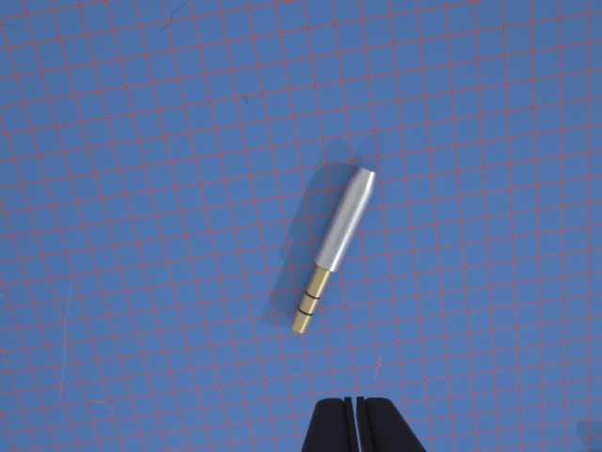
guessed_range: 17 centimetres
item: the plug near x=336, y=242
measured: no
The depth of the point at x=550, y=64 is 18 centimetres.
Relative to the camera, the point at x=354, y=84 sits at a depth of 18.2 centimetres.
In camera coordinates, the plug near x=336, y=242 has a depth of 18.8 centimetres.
